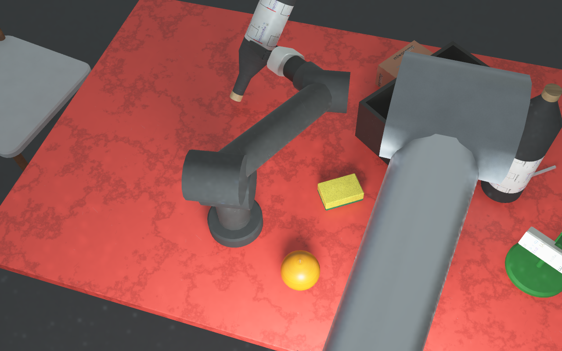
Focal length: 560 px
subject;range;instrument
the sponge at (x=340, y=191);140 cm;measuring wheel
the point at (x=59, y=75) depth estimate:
224.9 cm
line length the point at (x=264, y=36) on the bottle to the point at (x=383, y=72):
36.2 cm
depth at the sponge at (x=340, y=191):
140 cm
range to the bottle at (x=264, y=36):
146.9 cm
